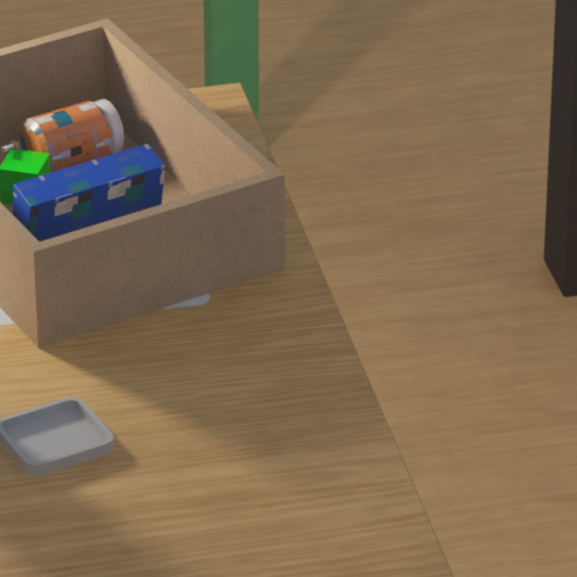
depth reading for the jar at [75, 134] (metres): 3.99
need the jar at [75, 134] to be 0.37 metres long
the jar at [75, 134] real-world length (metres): 0.11
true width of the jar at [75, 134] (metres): 0.06
